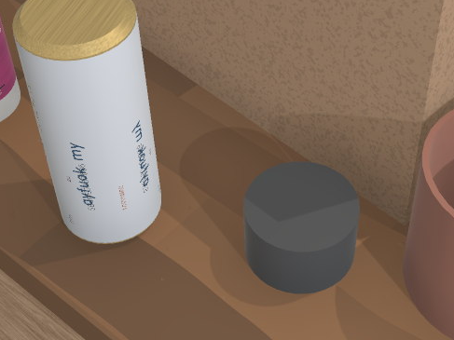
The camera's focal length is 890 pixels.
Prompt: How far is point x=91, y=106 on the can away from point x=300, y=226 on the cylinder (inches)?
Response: 4.5 in

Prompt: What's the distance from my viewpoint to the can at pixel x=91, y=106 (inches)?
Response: 15.2 in

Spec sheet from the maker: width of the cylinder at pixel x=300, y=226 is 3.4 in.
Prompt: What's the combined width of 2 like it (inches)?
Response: 6.8 in

